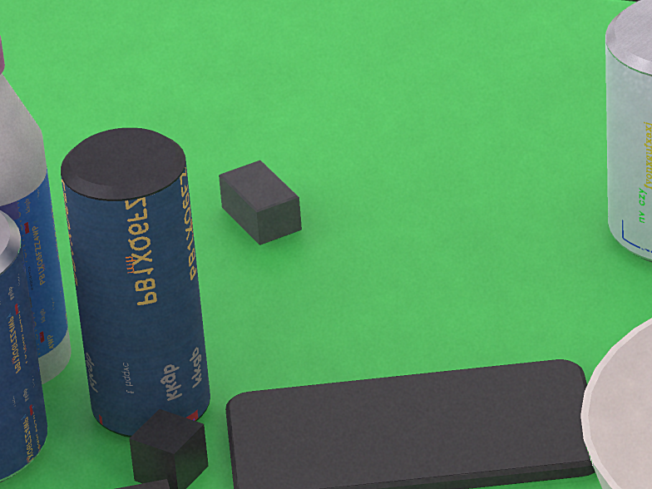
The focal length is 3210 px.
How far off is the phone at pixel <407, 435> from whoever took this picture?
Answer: 1.39 m
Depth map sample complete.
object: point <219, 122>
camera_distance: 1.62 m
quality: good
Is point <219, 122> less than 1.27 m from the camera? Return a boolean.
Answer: false
